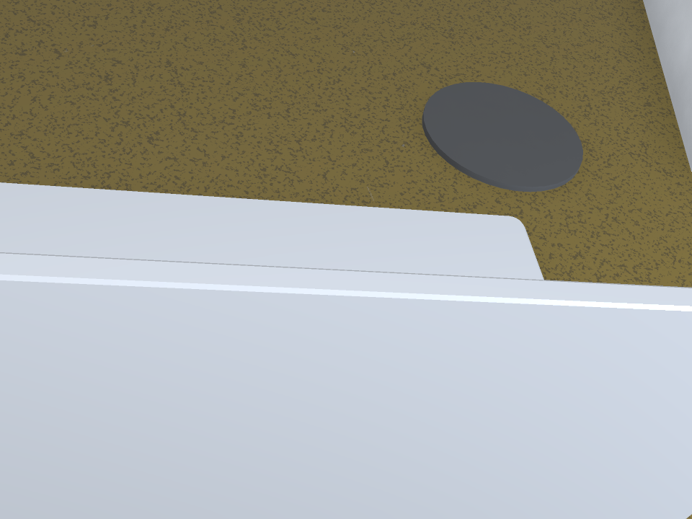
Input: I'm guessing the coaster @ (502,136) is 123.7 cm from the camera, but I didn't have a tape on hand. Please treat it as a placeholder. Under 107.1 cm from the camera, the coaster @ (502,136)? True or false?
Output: true
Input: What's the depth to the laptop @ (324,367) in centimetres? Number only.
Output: 30.4
